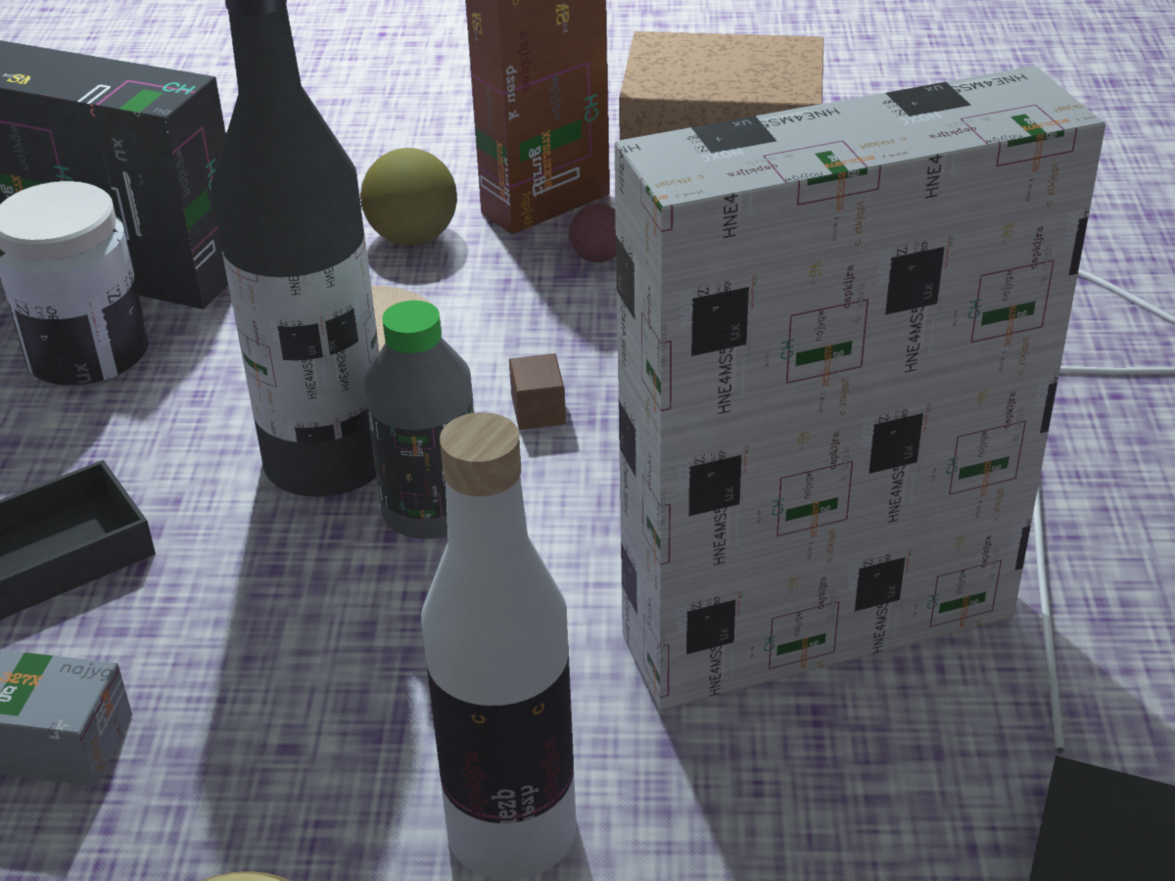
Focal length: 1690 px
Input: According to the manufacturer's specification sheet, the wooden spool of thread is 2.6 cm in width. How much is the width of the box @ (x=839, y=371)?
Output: 20.4 cm
